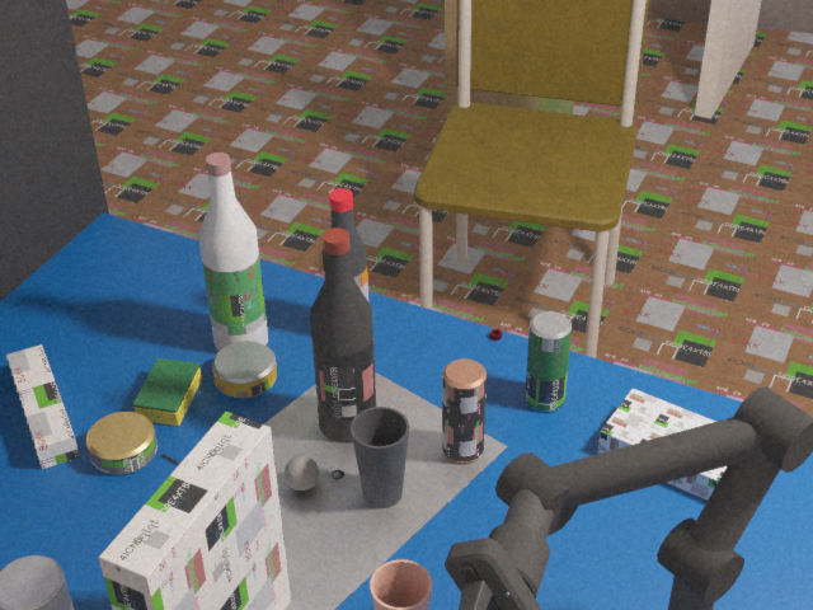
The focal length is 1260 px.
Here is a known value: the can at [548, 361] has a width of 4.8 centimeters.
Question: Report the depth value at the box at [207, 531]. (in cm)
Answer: around 106.5 cm

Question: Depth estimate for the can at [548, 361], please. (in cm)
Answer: around 143 cm

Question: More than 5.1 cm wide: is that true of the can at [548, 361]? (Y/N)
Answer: N

